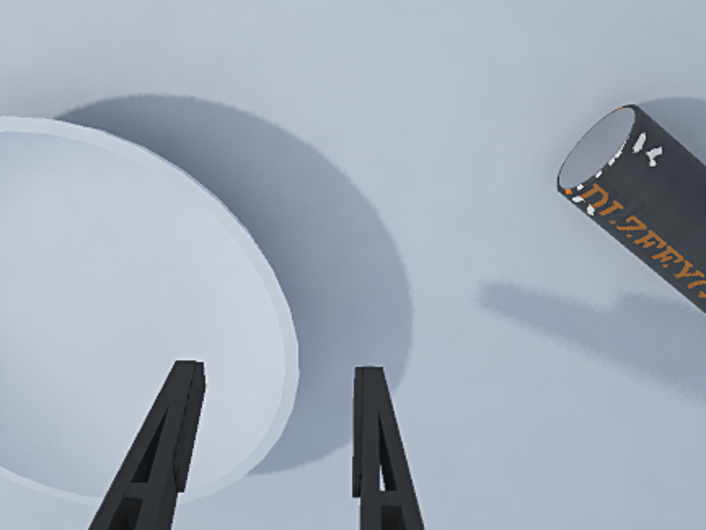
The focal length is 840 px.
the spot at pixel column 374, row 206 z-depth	7.1 inches.
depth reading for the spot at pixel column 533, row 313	7.4 inches.
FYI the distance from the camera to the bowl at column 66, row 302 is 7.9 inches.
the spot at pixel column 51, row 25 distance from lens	6.7 inches.
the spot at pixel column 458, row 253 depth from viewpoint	7.2 inches.
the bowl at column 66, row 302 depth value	7.9 inches.
